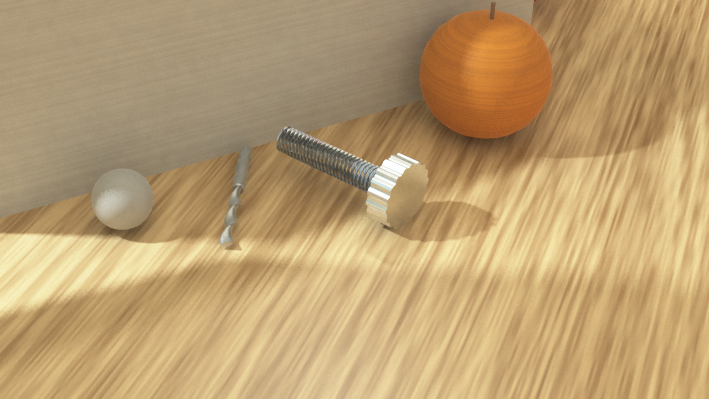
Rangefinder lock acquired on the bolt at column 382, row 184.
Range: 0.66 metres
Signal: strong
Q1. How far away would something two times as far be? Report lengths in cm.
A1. 132

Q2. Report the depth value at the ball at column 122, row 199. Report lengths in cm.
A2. 65

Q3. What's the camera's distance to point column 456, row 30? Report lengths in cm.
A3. 73.1

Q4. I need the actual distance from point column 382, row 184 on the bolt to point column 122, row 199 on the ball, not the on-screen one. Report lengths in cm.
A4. 13.9

